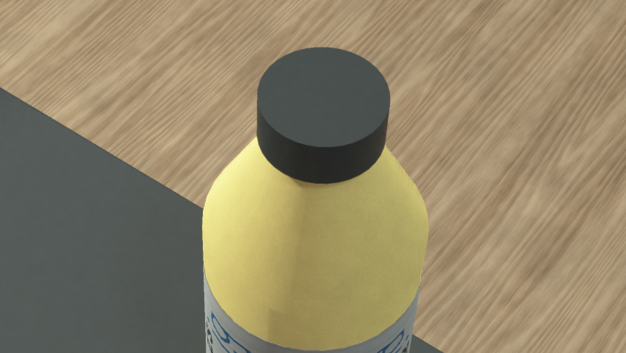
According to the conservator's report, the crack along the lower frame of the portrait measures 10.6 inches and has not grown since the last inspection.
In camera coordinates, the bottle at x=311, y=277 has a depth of 13.7 inches.
